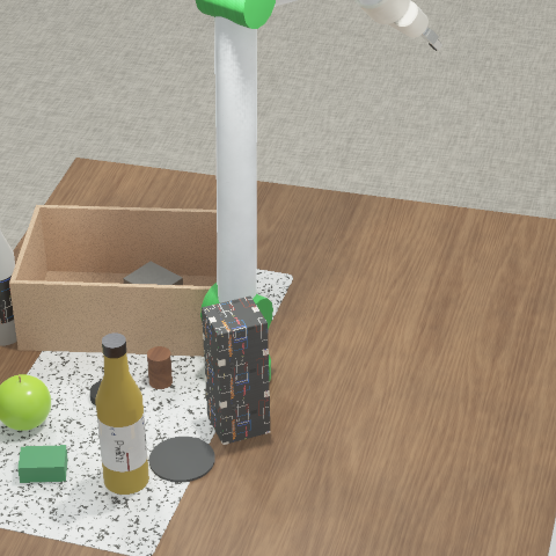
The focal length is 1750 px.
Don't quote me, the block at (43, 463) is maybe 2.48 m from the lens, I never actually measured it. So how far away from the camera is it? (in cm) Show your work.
Real size ≈ 6.2 cm
Edges: (18, 464), (66, 463)
Size in pixels = sqrt((66 - 18)^2 + (464 - 463)^2) = 48 px
Depth = focal length * real size / size in pixels = 1750 * 6.2 / 48 = 226.0 cm
